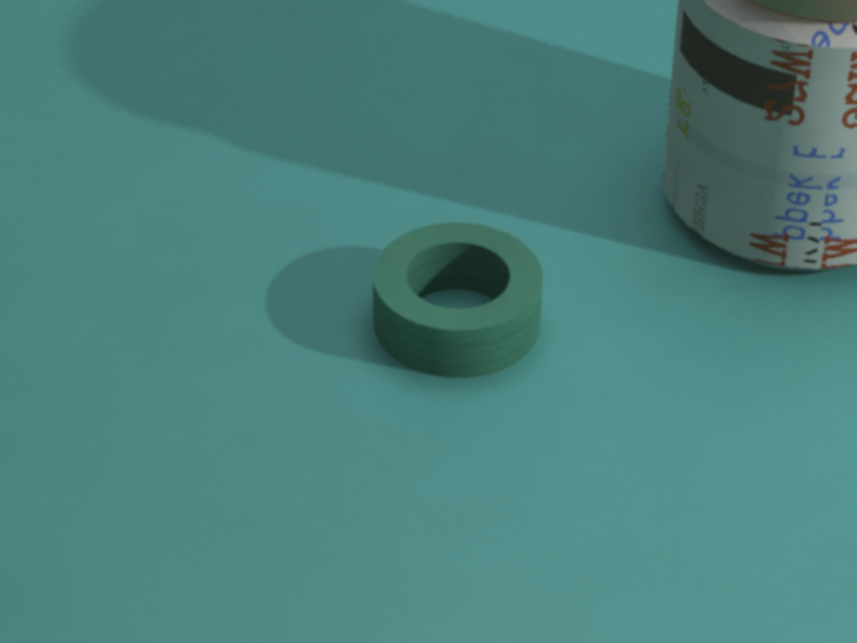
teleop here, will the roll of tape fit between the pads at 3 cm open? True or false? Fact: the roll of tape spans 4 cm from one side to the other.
False.
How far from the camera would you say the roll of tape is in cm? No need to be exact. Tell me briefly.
The camera is 59 cm from the roll of tape.
